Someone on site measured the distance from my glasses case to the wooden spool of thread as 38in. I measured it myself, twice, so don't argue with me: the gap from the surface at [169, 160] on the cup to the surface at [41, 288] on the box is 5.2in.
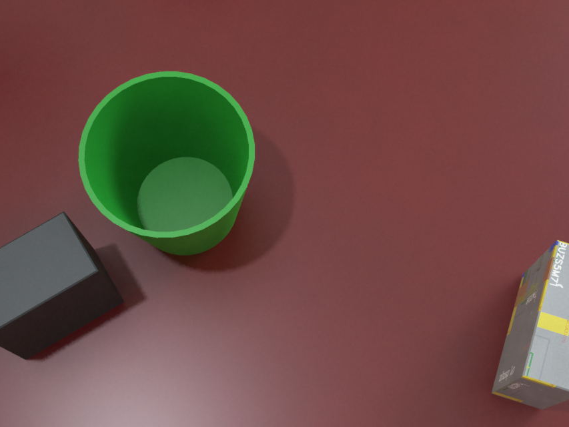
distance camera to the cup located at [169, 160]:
23.6in.
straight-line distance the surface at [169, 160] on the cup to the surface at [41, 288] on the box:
5.2in.
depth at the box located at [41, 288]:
19.7in.
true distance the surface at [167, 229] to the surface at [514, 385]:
8.5in.
